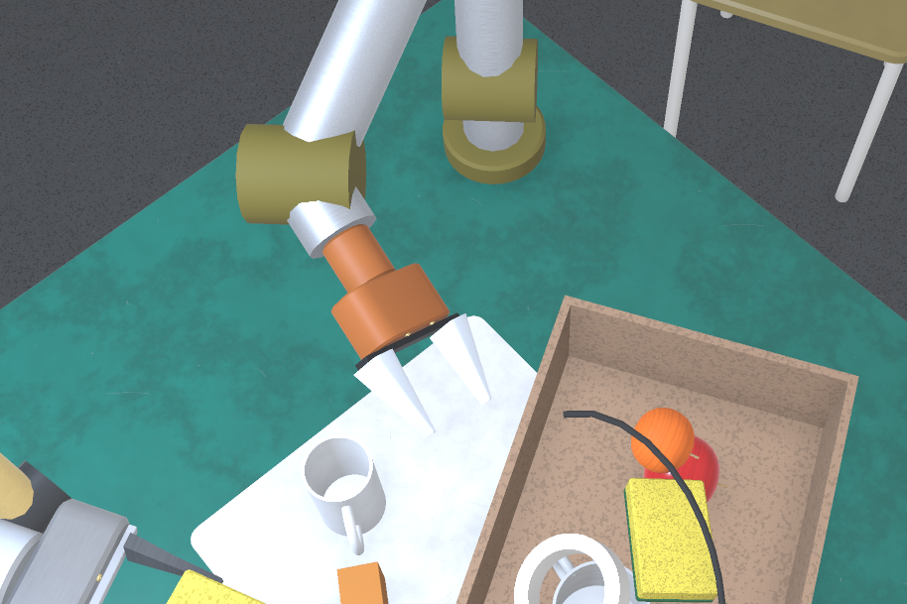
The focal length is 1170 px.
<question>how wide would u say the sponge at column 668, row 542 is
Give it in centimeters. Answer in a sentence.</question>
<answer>It's about 7.1 cm across.</answer>
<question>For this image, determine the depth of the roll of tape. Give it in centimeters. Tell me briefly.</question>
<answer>Close to 107.2 cm.</answer>
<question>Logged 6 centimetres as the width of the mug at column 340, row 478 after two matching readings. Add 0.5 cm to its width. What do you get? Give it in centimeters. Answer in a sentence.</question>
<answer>Going by the figure you gave, it's 6.5 cm.</answer>
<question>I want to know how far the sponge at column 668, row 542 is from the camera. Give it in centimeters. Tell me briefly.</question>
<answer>101.8 cm from the camera.</answer>
